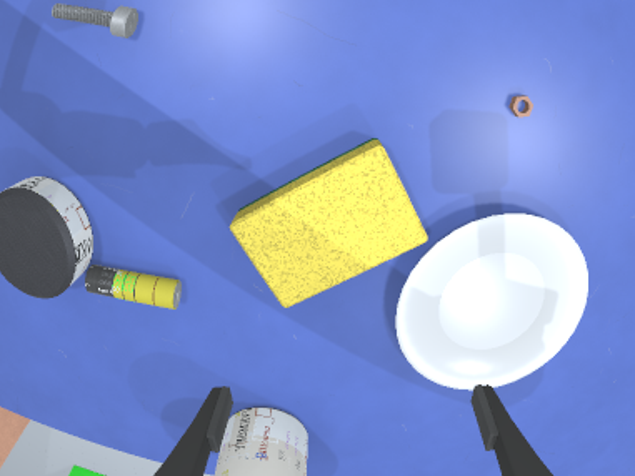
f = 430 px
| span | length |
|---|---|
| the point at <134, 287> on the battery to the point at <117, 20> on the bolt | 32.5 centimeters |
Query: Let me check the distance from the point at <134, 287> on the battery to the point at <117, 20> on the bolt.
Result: It's 32.5 centimeters, as stated.
